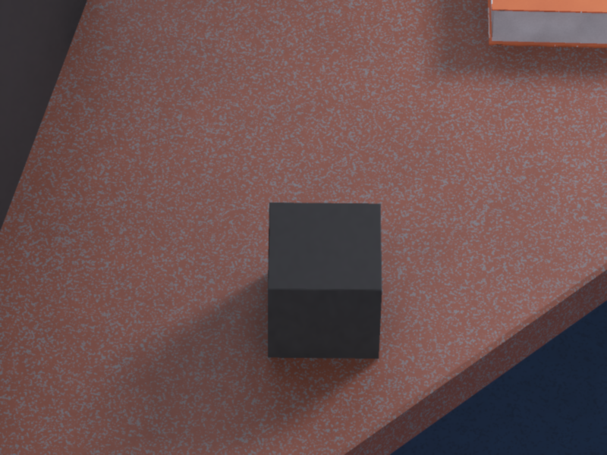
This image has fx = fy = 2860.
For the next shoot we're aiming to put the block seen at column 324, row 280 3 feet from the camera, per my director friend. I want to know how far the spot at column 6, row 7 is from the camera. roughly 4 feet
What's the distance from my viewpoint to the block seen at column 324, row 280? roughly 4 feet
